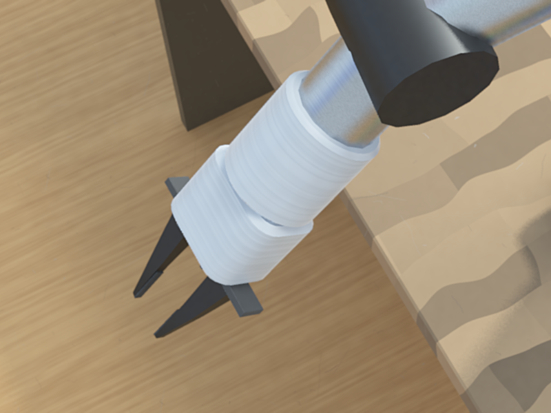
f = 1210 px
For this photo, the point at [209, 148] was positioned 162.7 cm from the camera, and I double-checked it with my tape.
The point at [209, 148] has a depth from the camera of 162.7 cm.
